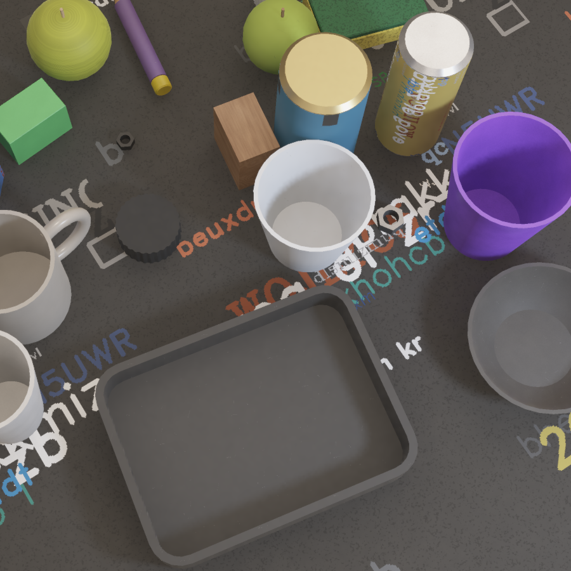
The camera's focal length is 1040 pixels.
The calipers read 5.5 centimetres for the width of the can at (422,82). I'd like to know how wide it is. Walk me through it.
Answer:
Real span = 5.5 cm (as stated)
Answer: 5.5 cm
